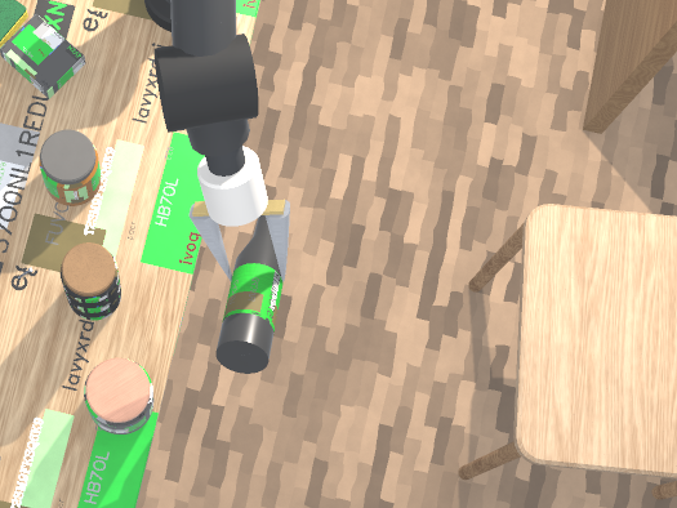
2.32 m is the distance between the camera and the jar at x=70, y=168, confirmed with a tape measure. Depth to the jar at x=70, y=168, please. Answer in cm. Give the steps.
Depth = 232.0 cm (as stated)
There's nothing to calculate: the depth is 232.0 cm.
